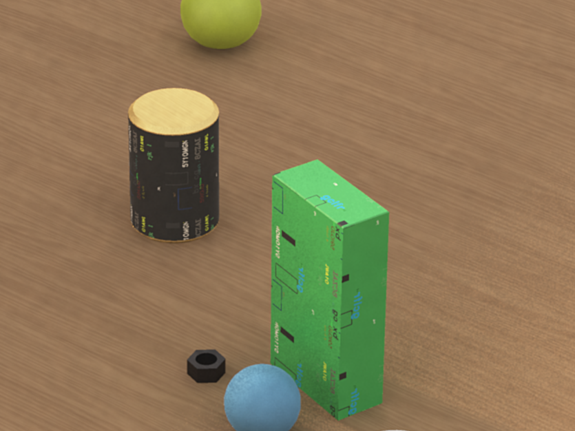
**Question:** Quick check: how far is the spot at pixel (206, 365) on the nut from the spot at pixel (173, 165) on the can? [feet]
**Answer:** about 0.7 ft

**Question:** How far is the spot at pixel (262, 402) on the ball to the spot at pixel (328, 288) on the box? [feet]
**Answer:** about 0.3 ft

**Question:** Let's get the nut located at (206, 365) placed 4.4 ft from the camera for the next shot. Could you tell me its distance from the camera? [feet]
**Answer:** about 6.7 ft

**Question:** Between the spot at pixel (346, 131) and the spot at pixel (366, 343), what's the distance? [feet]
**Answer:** about 1.4 ft

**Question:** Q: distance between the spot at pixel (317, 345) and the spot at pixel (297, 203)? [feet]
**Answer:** about 0.4 ft

